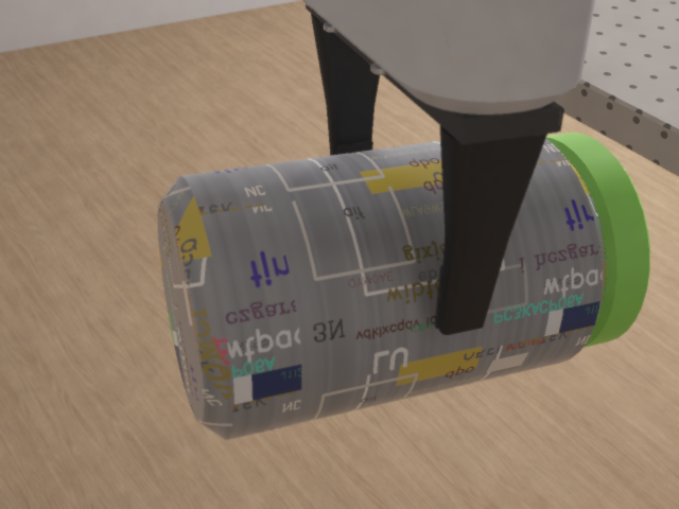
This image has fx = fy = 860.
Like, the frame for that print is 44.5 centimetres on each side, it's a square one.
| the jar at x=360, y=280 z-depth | 21.3 centimetres |
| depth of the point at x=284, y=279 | 20.7 centimetres |
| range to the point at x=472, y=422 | 149.3 centimetres |
